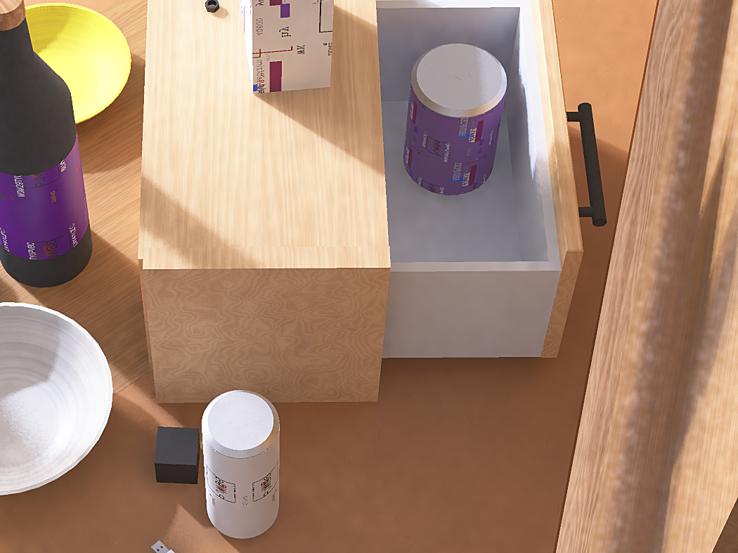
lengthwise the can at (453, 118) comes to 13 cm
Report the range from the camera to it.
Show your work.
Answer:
Real span ≈ 13.0 cm (your figure)
Edge pixels: (447, 195), (462, 43)
Span in pixels = √((462 - 447)² + (195 - 43)²) = 153 px
Focal length ≈ 1840 px
Depth = focal length × real span / span in pixels = 1840 × 13.0 / 153 = 156.3 cm
